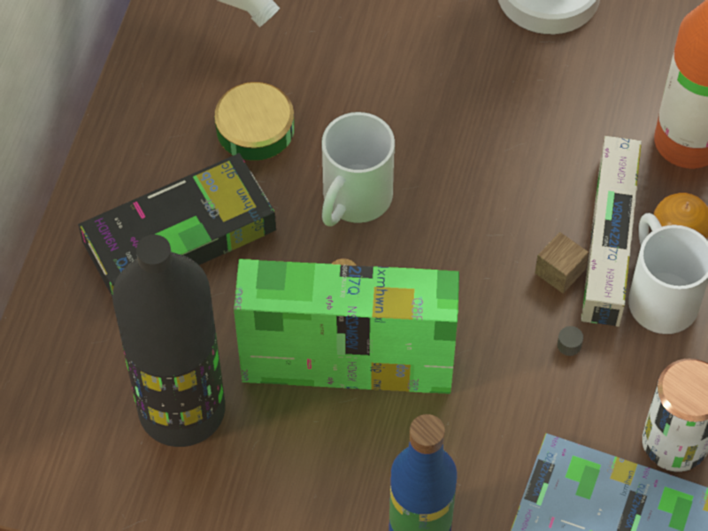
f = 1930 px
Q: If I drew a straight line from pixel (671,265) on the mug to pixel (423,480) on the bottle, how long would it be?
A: approx. 1.4 ft
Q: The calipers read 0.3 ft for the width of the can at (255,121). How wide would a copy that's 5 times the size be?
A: 1.5 ft
